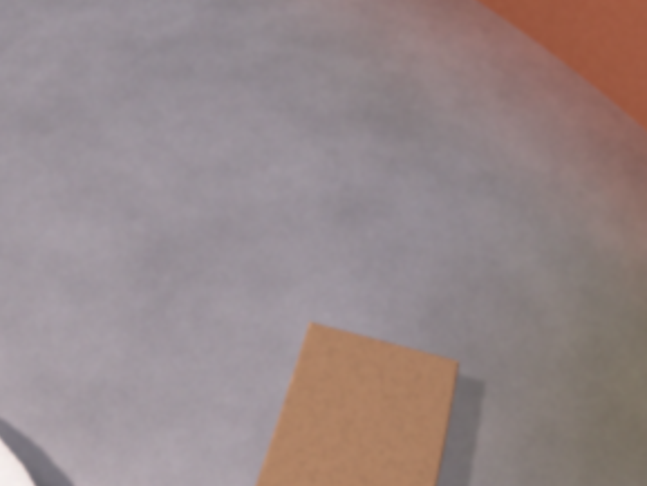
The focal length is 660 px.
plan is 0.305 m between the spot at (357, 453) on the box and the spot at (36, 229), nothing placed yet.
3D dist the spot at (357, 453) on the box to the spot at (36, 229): 0.156 m
